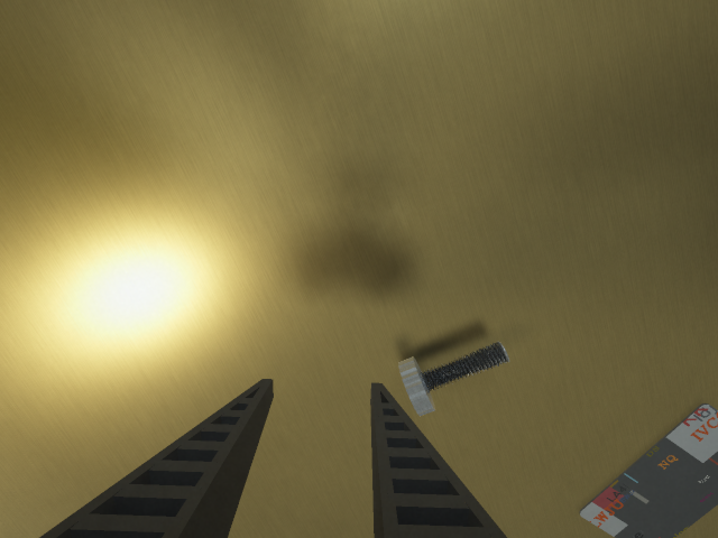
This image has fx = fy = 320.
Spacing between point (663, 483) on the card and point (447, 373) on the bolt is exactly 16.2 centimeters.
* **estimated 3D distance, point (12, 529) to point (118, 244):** 21.9 centimeters.
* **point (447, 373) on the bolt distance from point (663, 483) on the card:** 16.2 centimeters.
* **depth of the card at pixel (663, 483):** 19.4 centimeters.
